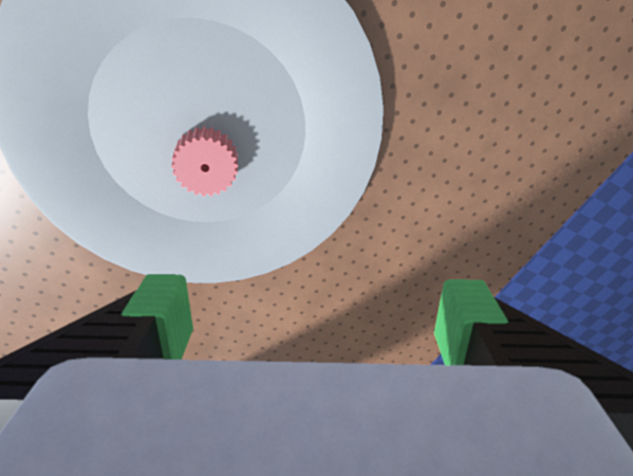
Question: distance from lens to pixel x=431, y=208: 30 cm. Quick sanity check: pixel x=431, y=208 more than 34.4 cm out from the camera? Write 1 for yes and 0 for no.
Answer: 0

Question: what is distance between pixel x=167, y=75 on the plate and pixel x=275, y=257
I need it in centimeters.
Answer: 12.8

